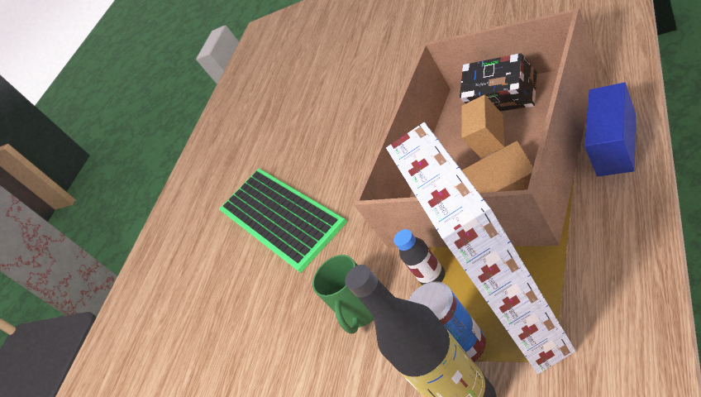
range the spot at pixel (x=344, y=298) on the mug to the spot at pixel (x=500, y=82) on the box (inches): 18.5
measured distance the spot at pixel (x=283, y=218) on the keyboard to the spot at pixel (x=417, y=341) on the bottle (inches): 25.4
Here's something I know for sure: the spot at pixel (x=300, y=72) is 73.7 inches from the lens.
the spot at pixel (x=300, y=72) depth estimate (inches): 73.7
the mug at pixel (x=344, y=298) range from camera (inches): 42.3
